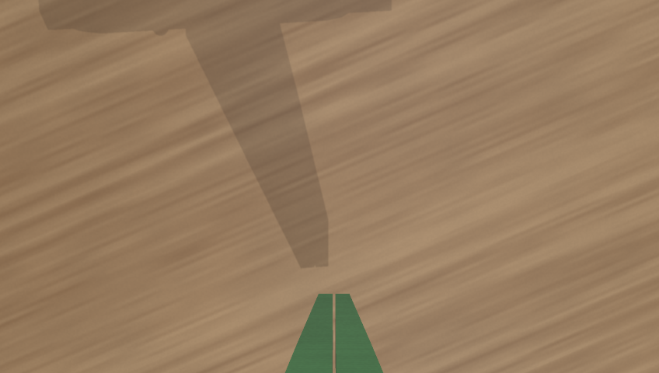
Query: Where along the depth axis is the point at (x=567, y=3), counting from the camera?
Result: 161 millimeters.
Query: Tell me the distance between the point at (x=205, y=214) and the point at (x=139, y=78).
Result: 50 millimeters.
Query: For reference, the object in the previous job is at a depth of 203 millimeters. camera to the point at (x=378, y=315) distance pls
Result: 170 millimeters.
